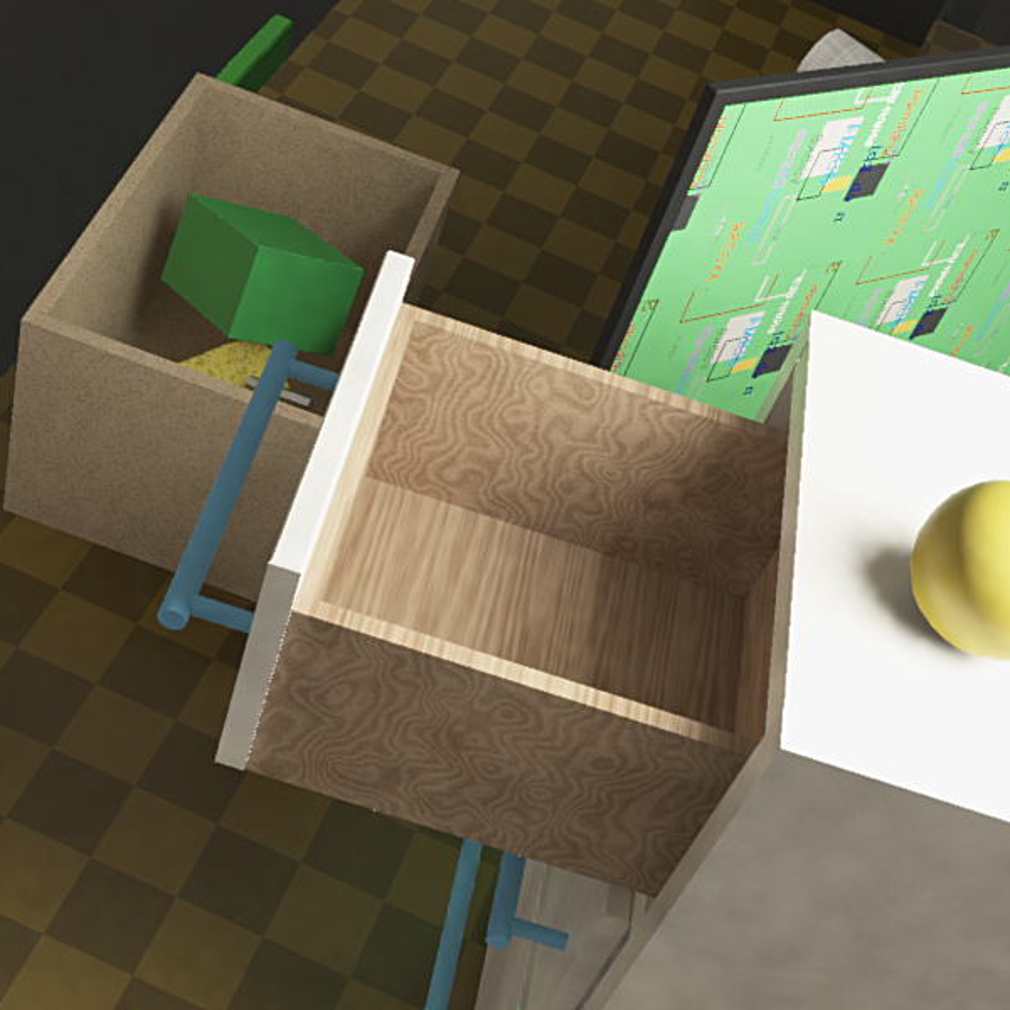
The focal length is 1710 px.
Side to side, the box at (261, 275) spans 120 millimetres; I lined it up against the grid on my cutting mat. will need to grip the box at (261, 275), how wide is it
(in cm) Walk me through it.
True size ≈ 12.0 cm (given)
There's nothing to calculate: the width is 12.0 cm.
